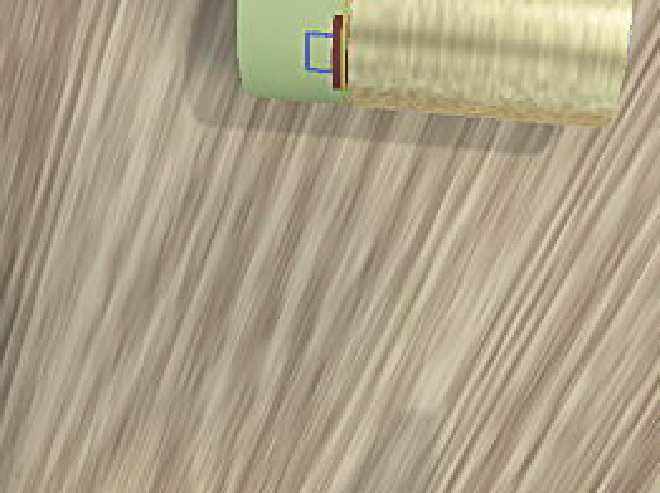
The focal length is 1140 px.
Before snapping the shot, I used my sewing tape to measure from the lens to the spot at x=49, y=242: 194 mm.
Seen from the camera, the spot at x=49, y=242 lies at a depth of 194 mm.
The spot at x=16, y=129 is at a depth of 186 mm.
